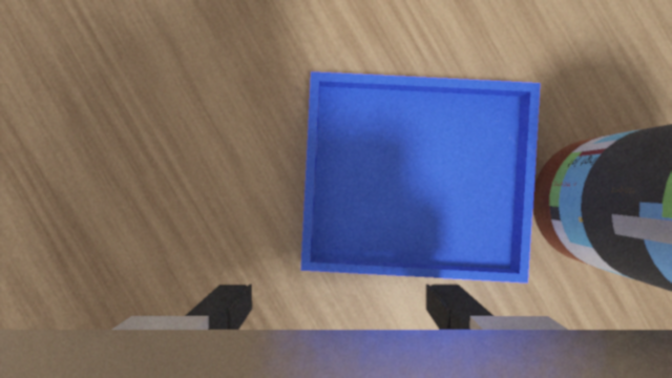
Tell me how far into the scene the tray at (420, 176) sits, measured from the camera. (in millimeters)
178
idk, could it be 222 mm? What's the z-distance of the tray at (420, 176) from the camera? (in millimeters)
178
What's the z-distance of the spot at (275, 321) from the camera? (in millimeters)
183
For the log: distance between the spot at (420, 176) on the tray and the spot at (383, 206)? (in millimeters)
24
